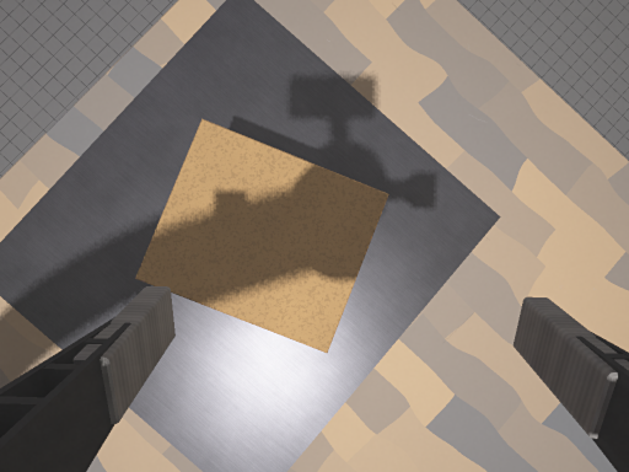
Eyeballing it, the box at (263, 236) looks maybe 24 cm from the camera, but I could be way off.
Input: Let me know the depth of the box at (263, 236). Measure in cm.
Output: approx. 23 cm
